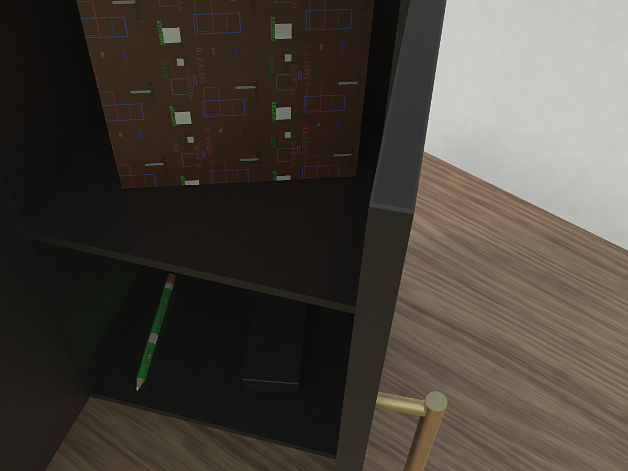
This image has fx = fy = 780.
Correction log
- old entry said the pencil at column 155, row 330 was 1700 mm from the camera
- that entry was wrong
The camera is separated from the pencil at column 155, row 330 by 750 mm.
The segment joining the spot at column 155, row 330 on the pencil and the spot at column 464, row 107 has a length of 1434 mm.
